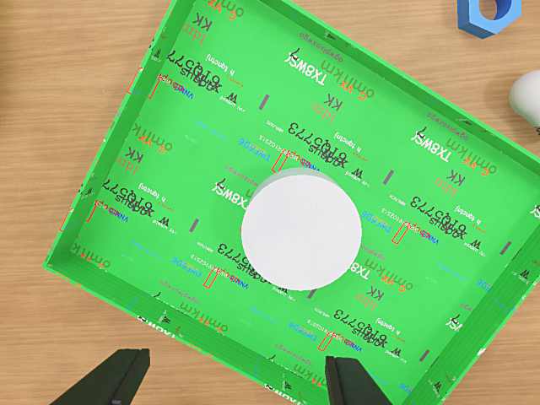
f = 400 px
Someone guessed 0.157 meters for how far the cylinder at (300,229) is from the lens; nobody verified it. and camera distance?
About 0.203 meters
